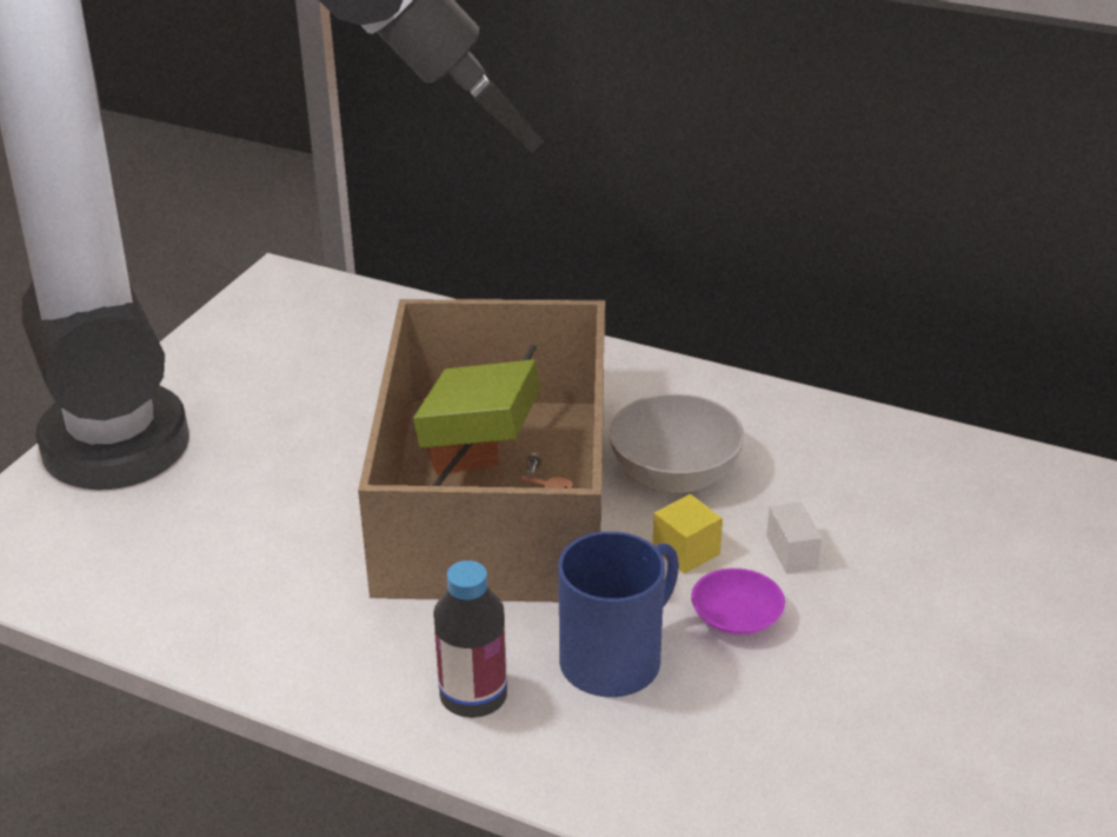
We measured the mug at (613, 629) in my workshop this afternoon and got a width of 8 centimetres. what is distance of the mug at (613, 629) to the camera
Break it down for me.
True size = 8.0 cm (from the question)
Edge pixels: (560, 604), (661, 624)
Size in the image = sqrt((661 - 560)^2 + (624 - 604)^2) = 103 px
Focal length ≈ 1570 px
Distance = focal length * true size / size in the image = 1570 * 8.0 / 103 = 121.9 cm
